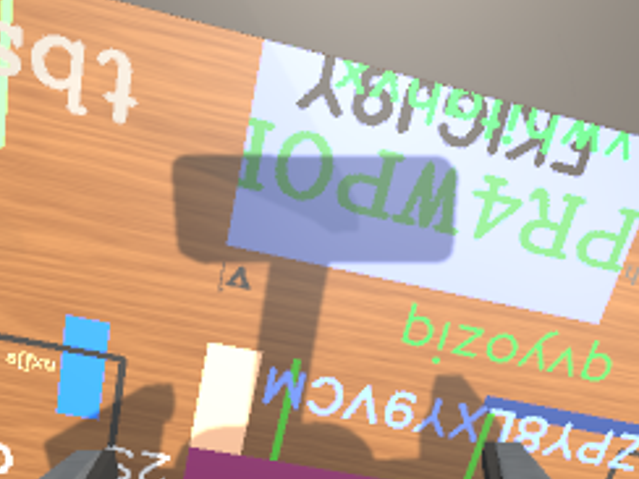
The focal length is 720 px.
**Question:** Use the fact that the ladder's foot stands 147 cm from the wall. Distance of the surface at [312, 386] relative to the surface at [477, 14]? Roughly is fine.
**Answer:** 11 cm

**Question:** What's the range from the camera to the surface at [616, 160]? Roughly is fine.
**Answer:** 18 cm, roughly.

